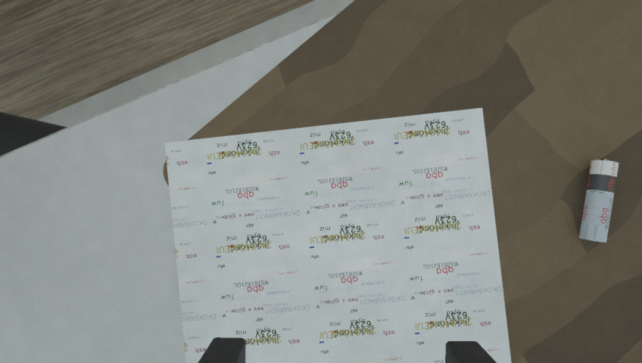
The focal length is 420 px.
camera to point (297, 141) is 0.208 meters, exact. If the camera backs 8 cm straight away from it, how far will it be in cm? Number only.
28.8
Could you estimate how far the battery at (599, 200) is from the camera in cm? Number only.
19.2
